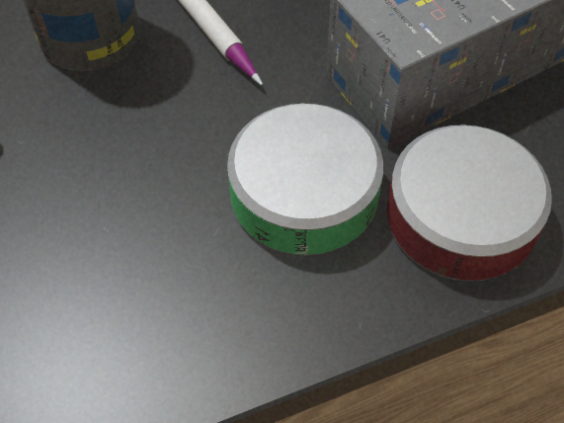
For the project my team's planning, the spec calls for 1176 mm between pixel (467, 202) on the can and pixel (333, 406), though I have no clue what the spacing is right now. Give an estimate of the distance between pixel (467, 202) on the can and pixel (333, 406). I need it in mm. The distance is about 884 mm.
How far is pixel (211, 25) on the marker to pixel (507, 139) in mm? About 204 mm apart.
